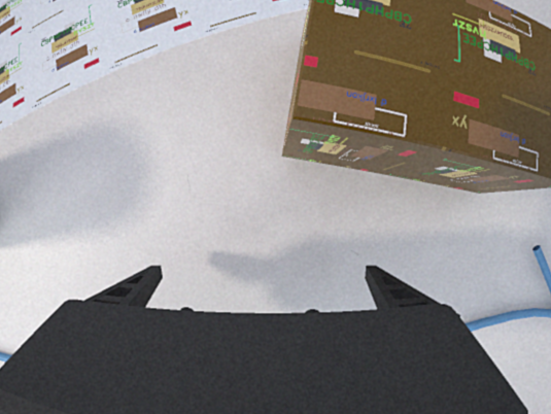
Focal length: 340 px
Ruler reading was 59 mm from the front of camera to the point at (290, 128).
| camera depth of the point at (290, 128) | 59 mm |
